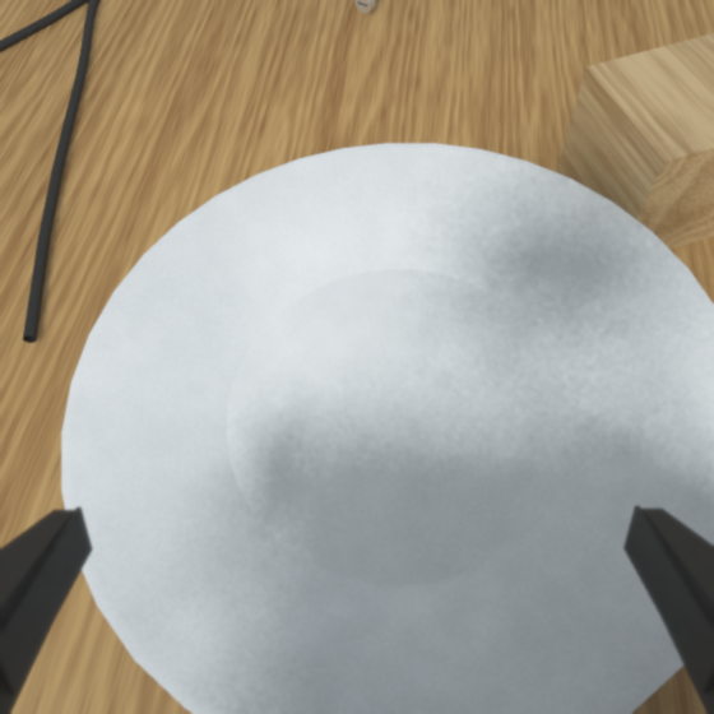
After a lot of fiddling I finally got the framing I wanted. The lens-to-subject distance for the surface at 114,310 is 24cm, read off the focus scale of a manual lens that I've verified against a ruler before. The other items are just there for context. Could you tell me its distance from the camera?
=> 24cm
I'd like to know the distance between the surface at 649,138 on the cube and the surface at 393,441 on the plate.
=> 15.2cm
